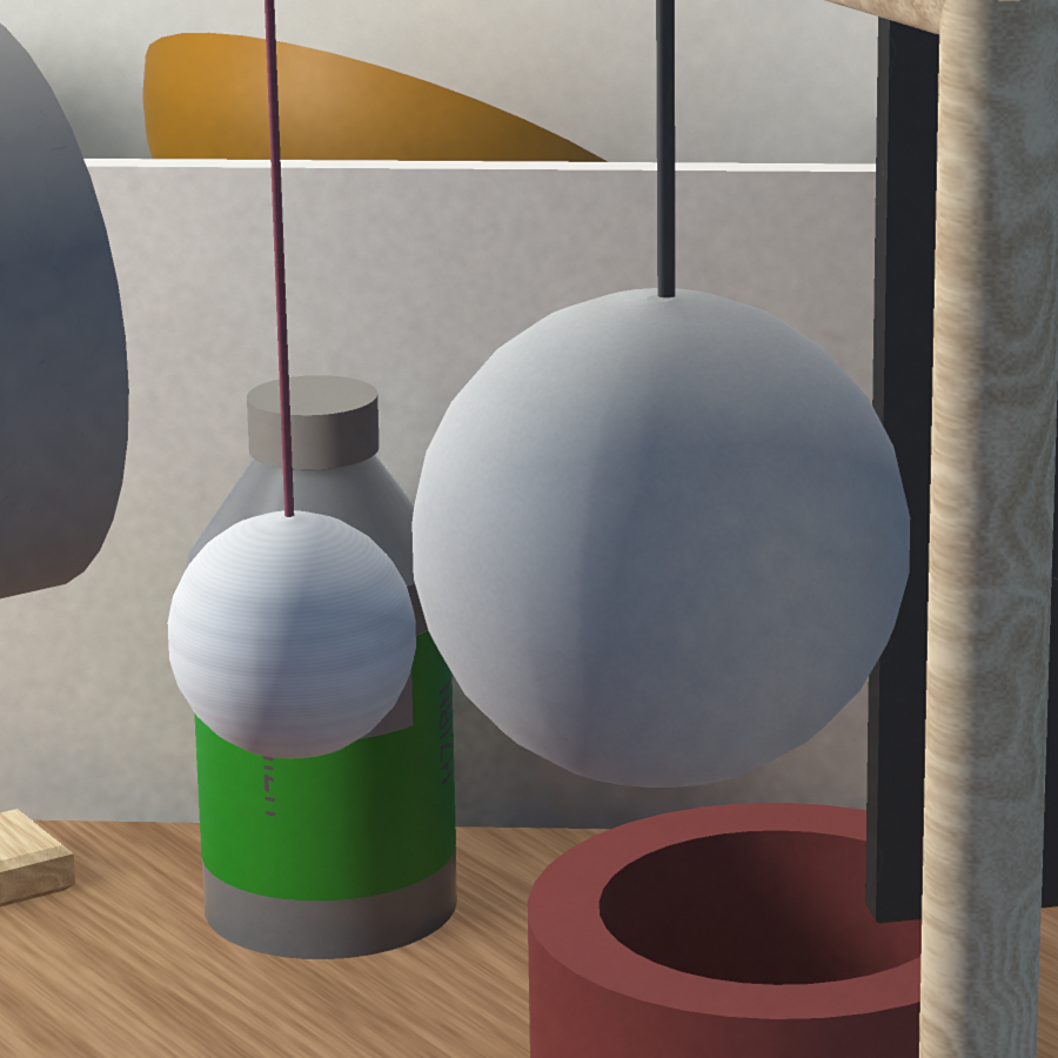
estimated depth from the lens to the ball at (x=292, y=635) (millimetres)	607
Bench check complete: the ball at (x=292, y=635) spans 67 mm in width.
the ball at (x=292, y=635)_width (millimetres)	67
